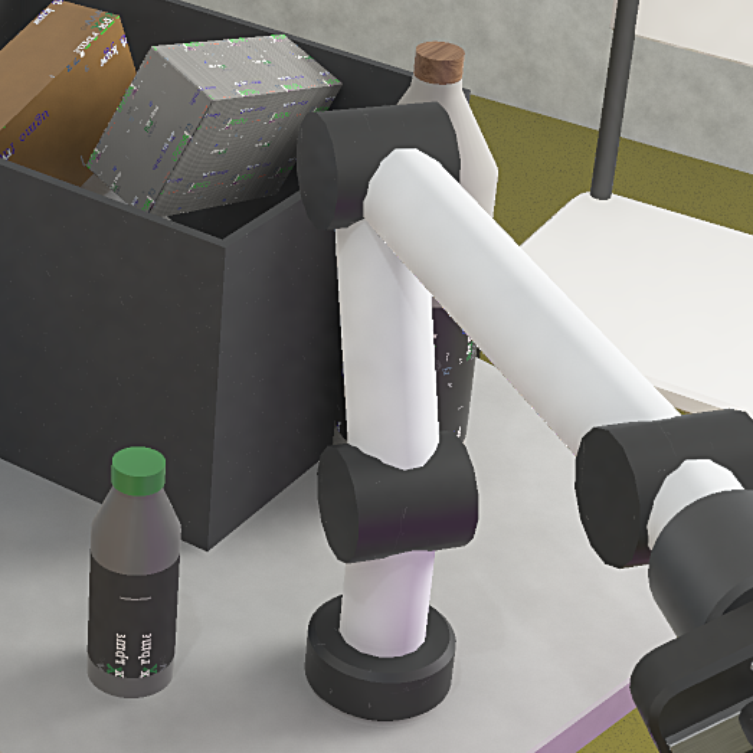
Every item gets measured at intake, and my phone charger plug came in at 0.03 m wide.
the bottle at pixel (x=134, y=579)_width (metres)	0.05
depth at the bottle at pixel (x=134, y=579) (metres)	1.26
